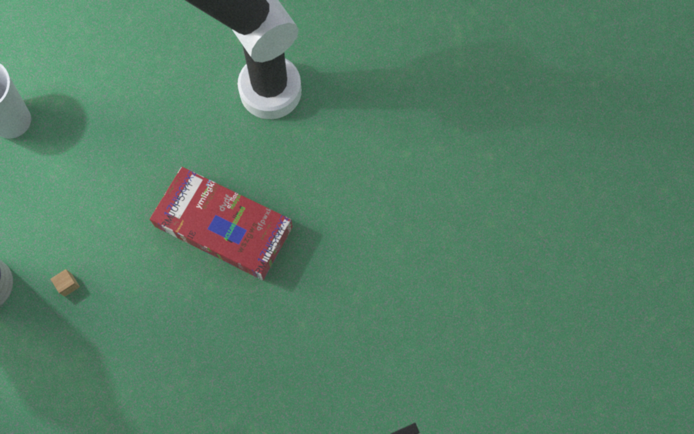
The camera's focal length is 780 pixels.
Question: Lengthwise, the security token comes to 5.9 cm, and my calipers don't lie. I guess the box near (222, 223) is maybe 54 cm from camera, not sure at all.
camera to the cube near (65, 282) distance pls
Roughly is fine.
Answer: Roughly 102 cm.

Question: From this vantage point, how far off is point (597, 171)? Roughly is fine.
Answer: Roughly 111 cm.

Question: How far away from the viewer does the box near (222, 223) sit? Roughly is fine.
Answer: Roughly 104 cm.

